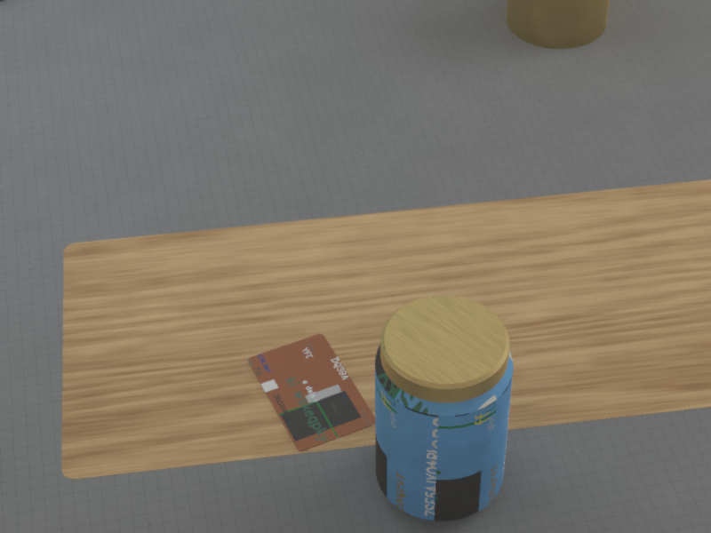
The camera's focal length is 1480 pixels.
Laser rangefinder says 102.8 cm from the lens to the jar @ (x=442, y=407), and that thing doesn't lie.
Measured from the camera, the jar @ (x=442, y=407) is 102.8 cm away.
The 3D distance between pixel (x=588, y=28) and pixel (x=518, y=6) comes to 7.7 cm.
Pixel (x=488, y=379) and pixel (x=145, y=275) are 41.1 cm apart.
